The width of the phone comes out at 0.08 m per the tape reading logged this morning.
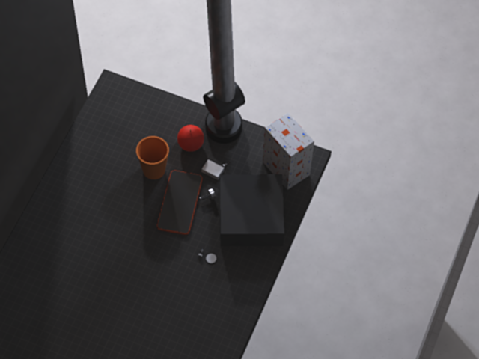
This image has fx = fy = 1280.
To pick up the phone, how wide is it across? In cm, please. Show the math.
Actual size ~ 8.0 cm (as stated)
Answer: 8.0 cm
